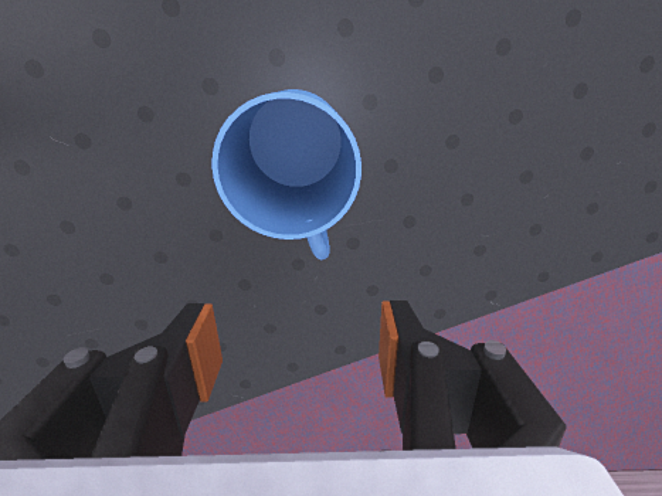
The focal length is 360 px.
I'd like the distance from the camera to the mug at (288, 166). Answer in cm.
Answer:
The depth is 30.8 centimetres.
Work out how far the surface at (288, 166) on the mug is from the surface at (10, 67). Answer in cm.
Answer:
~21.6 centimetres
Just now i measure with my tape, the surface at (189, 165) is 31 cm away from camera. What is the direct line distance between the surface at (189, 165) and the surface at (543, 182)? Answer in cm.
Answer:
32.4 centimetres
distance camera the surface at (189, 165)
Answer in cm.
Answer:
The stated value is 31 centimetres.
